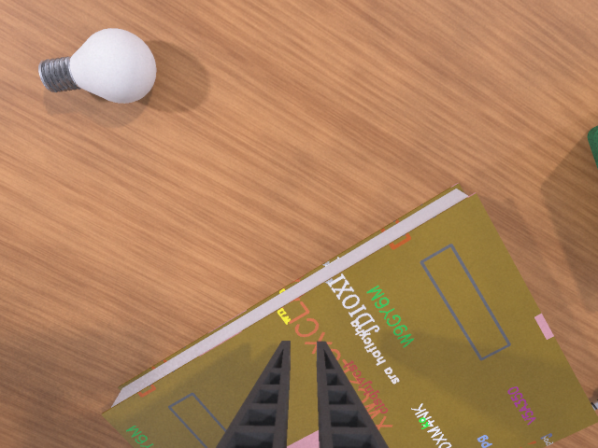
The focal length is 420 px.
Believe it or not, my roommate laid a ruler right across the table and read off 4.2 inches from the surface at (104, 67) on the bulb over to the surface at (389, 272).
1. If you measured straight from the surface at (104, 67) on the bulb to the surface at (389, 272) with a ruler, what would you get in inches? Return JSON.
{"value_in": 4.2}
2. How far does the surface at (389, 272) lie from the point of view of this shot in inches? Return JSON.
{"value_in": 5.6}
